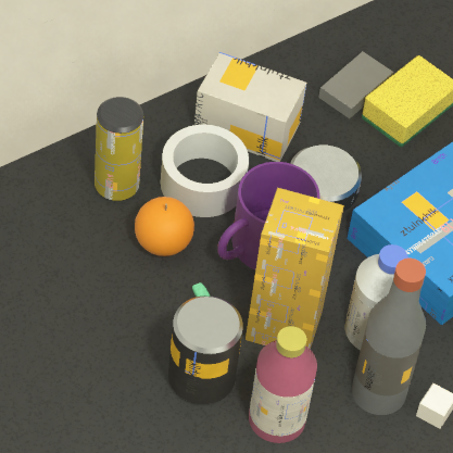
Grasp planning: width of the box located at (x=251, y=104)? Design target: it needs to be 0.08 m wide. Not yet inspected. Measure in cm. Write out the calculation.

Depth ≈ 232.1 cm
Endpoints: (237, 137), (263, 67)
Size in the image = √((263 − 237)² + (137 − 67)²) = 75 px
Focal length ≈ 1960 px
Real size = depth × size in the image / focal length = 232.1 × 75 / 1960 = 8.9 cm
